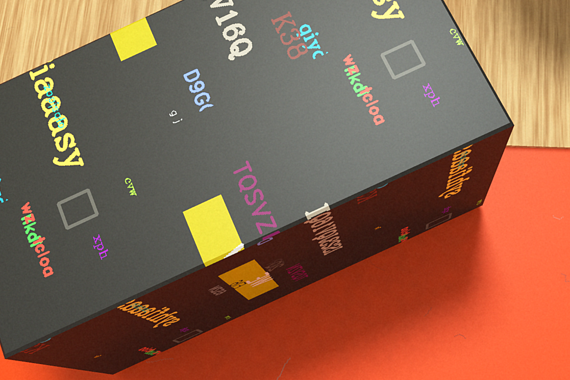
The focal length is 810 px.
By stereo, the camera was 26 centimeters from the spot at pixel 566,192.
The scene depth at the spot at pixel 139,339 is 23 centimeters.
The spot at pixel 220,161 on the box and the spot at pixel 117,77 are 4 centimeters apart.
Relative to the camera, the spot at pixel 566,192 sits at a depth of 26 centimeters.
